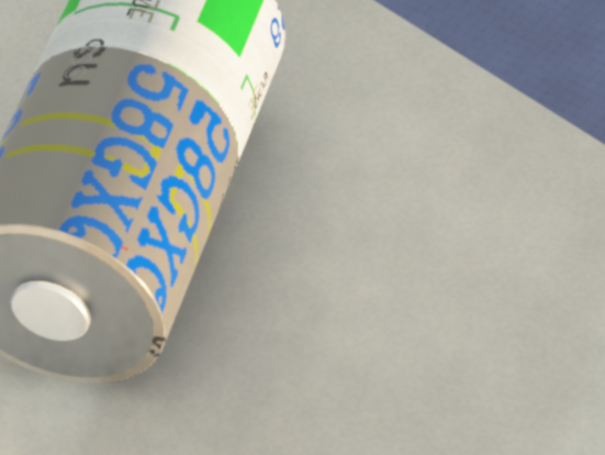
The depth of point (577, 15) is 2.358 meters.
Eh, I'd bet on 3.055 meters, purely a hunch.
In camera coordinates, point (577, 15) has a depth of 2.358 meters.
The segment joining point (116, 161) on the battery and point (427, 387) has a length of 0.055 meters.
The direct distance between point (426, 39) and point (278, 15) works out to 0.034 meters.
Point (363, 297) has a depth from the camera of 0.447 meters.
